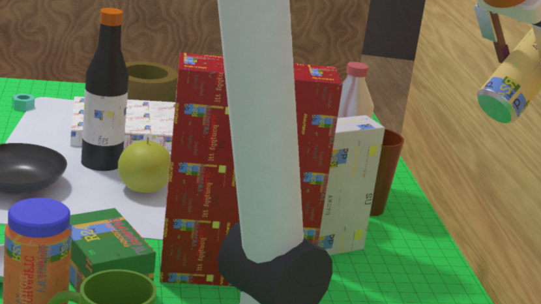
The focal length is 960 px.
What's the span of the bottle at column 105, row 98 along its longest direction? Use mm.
About 236 mm.
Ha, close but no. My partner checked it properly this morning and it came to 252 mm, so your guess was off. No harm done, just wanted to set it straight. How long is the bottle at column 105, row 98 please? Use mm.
I'll go with the given 252 mm.
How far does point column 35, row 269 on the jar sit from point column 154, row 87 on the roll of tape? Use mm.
It comes to 763 mm.
